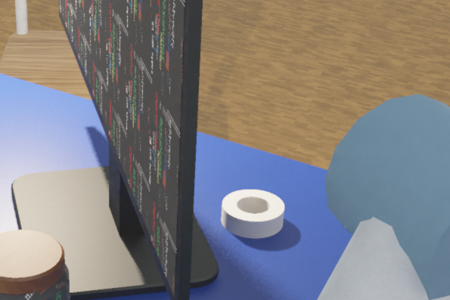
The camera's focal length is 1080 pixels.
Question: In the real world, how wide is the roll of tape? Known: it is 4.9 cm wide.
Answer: 4.9 cm.

